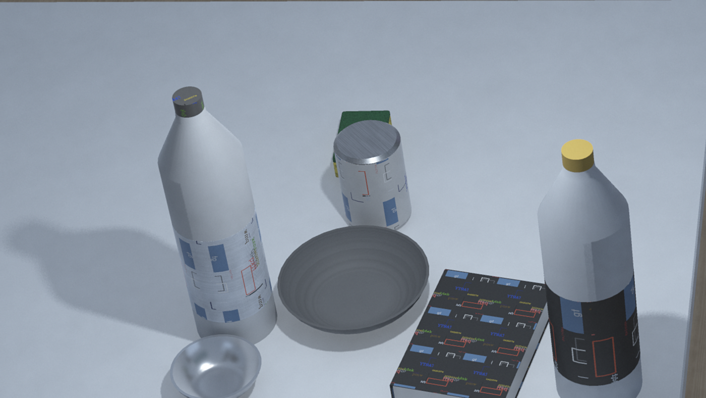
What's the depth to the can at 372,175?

2.71 metres

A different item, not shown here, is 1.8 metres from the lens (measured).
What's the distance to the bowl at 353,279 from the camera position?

2.71 metres

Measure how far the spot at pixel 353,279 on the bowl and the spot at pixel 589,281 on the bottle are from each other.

0.39 metres

